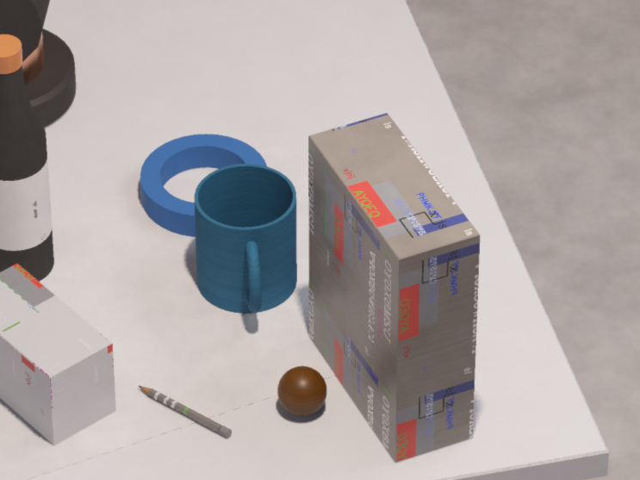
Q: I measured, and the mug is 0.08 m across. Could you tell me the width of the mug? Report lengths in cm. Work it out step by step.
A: True span ≈ 8.0 cm (as stated)
There's nothing to calculate: the width is 8.0 cm.
